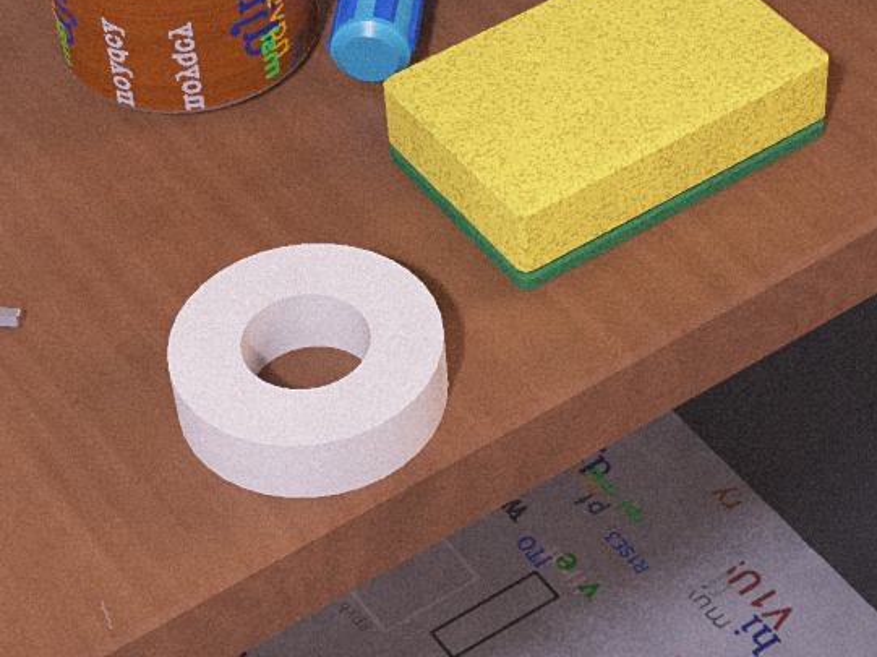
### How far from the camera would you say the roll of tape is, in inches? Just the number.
23.9

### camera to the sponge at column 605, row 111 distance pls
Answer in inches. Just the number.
26.1

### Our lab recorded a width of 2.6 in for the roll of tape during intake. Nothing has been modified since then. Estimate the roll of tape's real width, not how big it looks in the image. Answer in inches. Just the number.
2.6

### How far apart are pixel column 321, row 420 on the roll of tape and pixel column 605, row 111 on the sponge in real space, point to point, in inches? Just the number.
4.7

